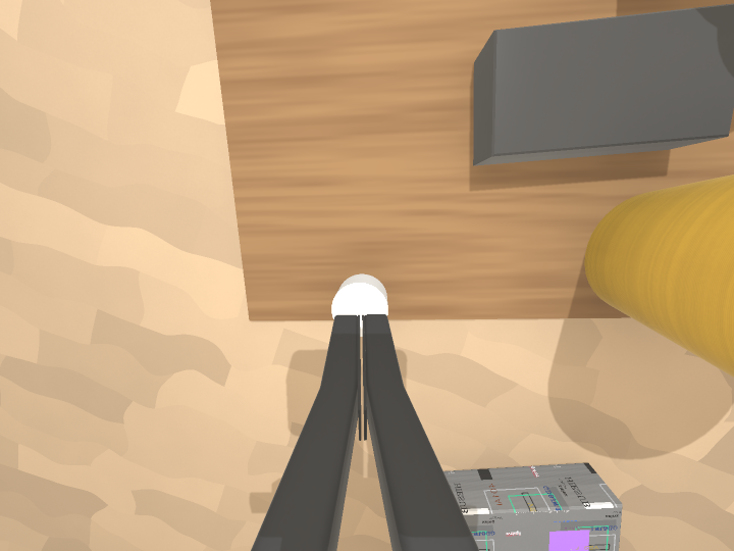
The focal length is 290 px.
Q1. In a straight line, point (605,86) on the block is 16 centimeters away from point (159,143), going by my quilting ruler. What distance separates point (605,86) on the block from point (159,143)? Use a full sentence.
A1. Between point (605,86) on the block and point (159,143), the distance is 16 centimeters.

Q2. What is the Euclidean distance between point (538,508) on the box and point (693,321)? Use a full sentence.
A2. In the real scene, point (538,508) on the box and point (693,321) are separated by 10.1 centimeters, point to point.

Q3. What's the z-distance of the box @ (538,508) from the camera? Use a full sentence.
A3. Along the camera's viewing axis, the box @ (538,508) is 12.2 centimeters out.

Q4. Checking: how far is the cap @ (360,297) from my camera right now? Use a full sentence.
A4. The camera sees the cap @ (360,297) at a depth of 10.9 centimeters.

